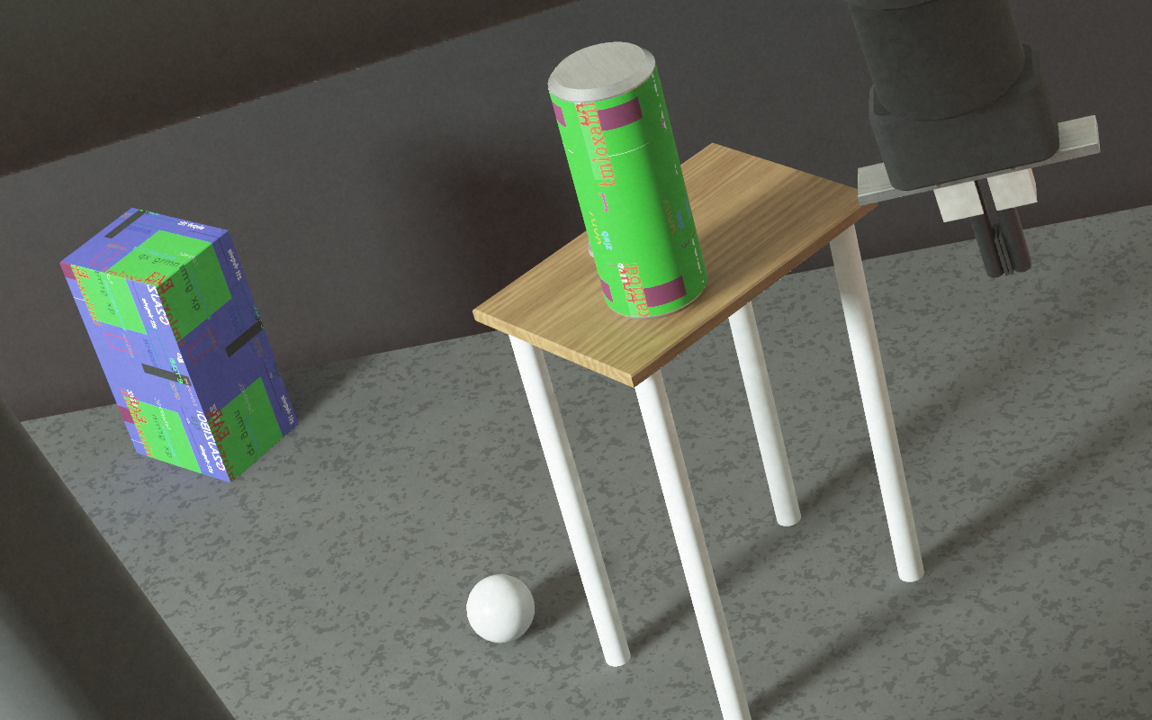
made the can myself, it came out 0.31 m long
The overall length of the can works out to 0.31 m.
